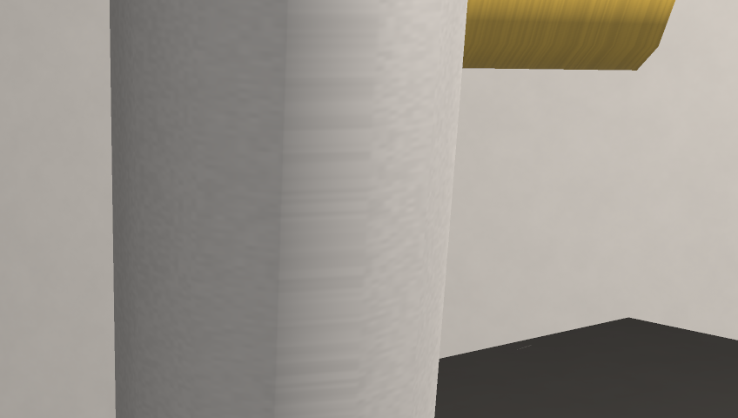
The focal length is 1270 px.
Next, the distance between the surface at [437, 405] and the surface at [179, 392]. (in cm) approx. 82.7 centimetres
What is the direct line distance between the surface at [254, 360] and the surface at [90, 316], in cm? approx. 233.2 centimetres
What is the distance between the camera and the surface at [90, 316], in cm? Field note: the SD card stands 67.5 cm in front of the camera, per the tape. approx. 247.8 centimetres
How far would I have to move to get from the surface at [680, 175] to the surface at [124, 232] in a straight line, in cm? approx. 207.9 centimetres
